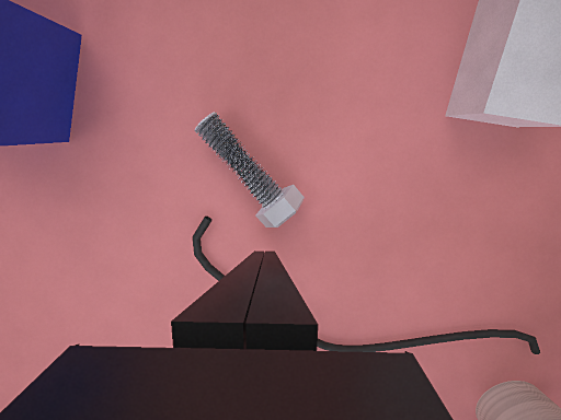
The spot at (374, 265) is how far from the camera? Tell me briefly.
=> 7.4 inches, roughly.
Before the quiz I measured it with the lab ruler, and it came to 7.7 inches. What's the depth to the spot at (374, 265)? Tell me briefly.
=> It's 7.7 inches away.
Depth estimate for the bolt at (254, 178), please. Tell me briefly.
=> It's 6.3 inches away.
